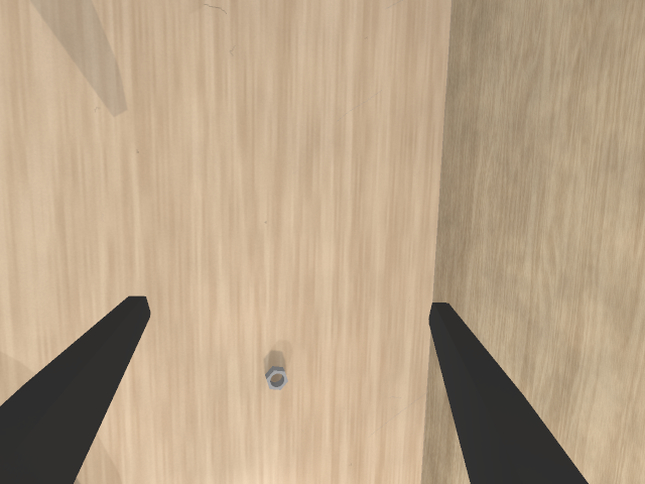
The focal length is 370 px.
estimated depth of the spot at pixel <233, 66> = 16.3 cm
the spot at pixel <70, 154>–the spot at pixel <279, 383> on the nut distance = 13.7 cm
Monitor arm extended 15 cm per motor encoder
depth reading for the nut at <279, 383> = 18.6 cm
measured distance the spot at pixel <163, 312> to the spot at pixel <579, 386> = 39.2 cm
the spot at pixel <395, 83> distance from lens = 18.6 cm
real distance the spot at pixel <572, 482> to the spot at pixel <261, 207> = 14.3 cm
